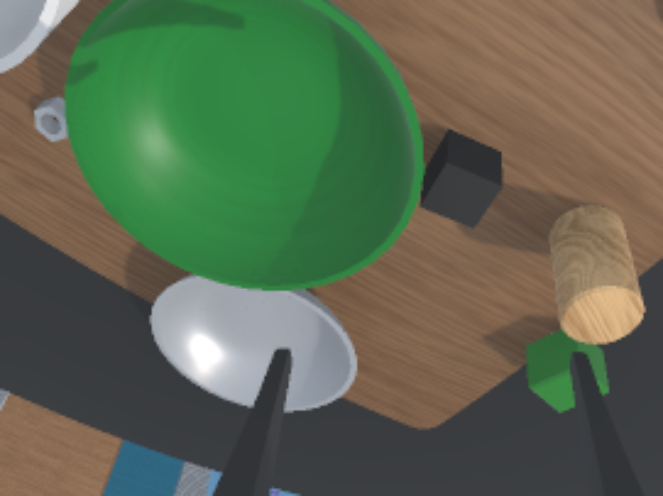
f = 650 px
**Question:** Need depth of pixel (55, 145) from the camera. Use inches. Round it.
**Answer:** 11

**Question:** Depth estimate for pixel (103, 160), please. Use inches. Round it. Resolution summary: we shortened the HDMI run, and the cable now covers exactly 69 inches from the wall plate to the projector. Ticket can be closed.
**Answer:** 9

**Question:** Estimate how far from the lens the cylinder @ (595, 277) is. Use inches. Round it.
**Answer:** 8

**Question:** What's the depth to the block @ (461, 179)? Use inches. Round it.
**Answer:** 9

